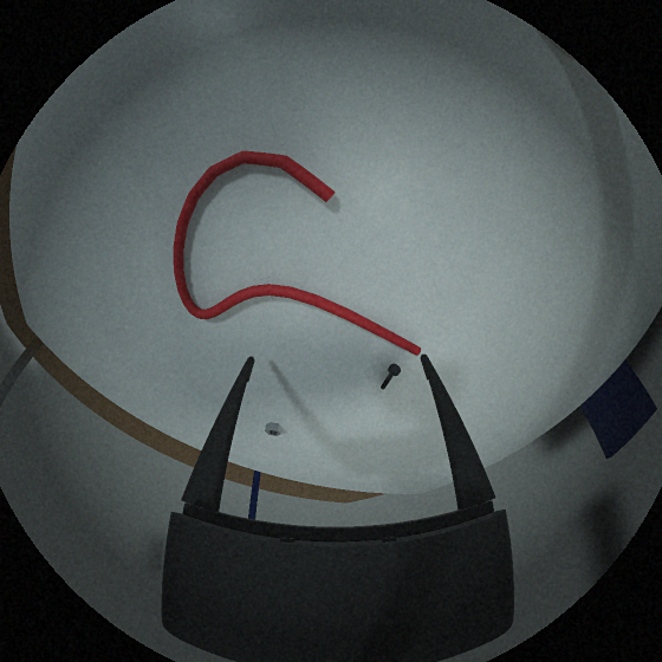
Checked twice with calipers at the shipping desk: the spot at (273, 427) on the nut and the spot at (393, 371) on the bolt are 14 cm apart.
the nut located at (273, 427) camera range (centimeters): 22
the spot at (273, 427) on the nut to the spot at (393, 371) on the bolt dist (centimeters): 14
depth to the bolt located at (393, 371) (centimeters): 16.3
